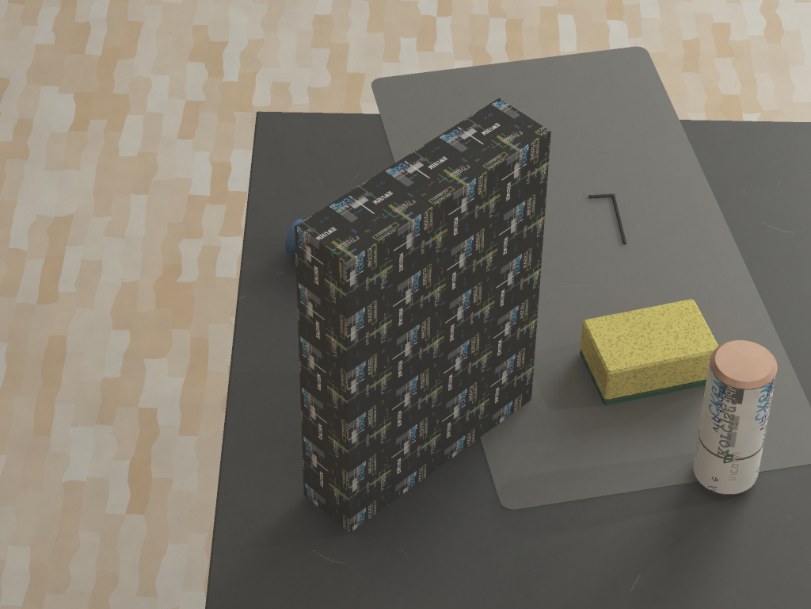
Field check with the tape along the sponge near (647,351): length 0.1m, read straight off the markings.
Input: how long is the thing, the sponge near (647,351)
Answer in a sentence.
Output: The overall length of the sponge near (647,351) works out to 0.1m.
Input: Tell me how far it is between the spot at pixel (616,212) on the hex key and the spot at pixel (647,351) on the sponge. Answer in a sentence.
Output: From the spot at pixel (616,212) on the hex key to the spot at pixel (647,351) on the sponge it is 0.2m.
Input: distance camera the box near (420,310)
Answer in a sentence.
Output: In camera coordinates, the box near (420,310) has a depth of 1.5m.
